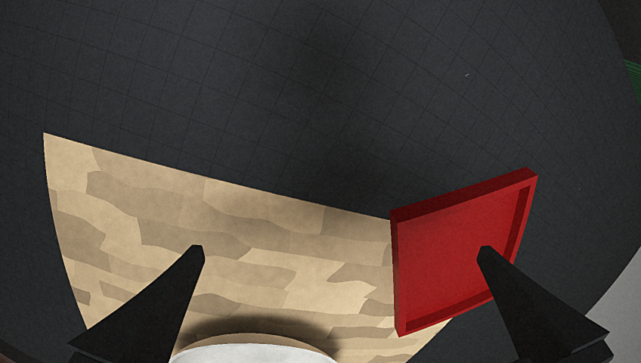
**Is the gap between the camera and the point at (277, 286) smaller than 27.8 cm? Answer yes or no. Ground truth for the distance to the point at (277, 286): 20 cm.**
yes

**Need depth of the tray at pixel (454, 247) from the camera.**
20.8 cm

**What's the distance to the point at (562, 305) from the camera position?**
5.4 cm

